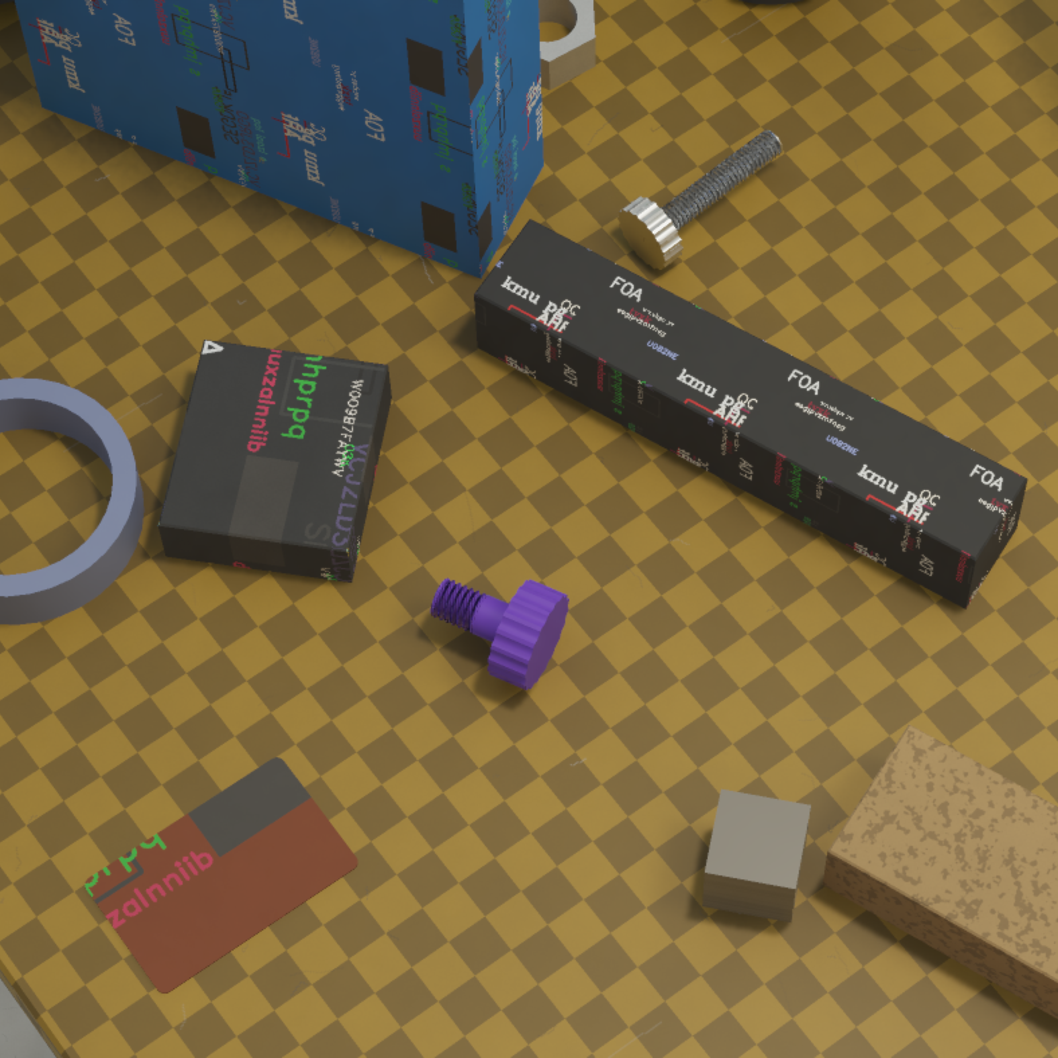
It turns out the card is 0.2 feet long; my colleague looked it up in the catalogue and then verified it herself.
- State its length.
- It's 0.2 feet long.
